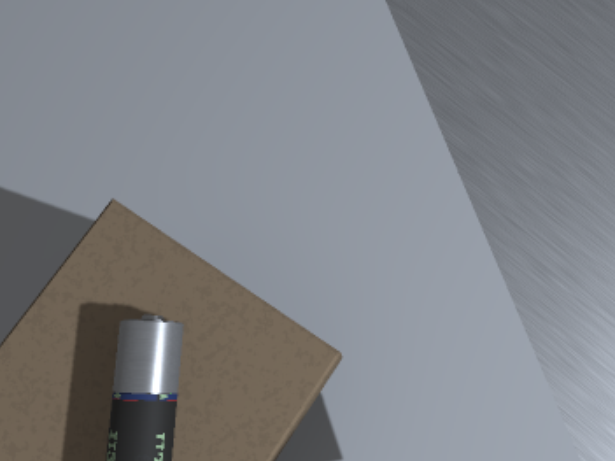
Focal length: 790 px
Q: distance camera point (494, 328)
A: About 28.7 centimeters
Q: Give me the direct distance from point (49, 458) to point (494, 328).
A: About 16 centimeters
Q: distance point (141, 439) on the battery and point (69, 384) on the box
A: About 2.8 centimeters
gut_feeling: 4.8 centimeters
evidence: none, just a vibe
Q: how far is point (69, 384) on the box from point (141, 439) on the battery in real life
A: About 2.8 centimeters
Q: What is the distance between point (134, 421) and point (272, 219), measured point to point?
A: About 13 centimeters
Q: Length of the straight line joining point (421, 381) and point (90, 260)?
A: About 13.6 centimeters
